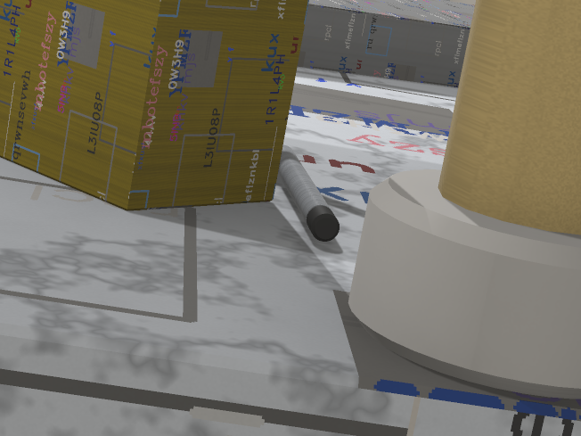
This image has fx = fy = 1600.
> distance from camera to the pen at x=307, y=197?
48 centimetres
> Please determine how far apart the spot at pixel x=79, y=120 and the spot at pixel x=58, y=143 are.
1 centimetre
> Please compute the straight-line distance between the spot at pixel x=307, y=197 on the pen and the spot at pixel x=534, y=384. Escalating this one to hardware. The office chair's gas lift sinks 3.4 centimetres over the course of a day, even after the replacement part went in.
14 centimetres
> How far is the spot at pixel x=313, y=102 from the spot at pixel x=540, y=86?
36 centimetres
